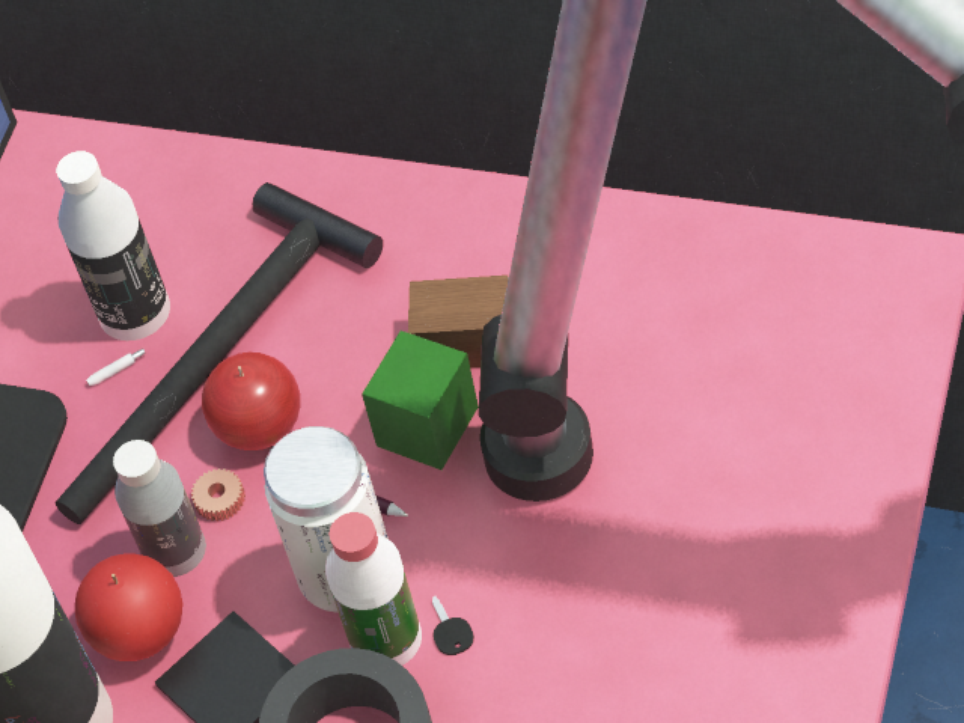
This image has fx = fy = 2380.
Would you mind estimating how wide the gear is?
4 cm

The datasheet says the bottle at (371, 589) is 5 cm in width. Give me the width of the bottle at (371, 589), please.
5 cm

